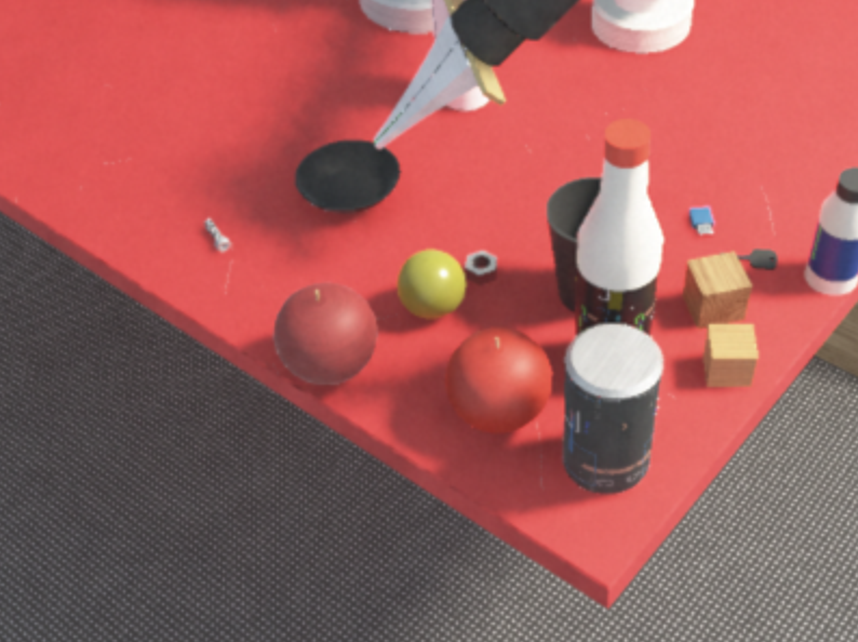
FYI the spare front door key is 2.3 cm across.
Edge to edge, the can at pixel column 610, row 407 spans 6 cm.
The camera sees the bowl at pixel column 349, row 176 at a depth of 109 cm.
